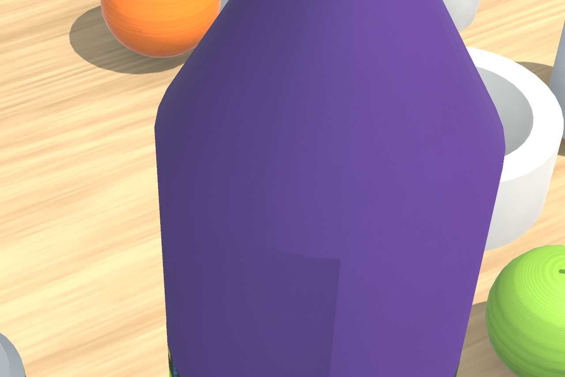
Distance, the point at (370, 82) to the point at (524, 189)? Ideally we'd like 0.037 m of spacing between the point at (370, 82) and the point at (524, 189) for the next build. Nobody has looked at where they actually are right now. 0.324 m.
